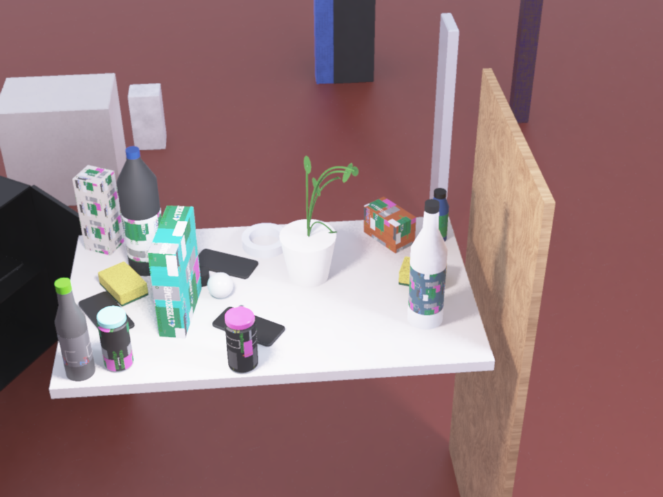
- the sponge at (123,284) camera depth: 2.27 meters.
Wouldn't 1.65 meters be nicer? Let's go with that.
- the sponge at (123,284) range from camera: 2.27 meters.
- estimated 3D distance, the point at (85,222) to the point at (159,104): 2.05 meters.
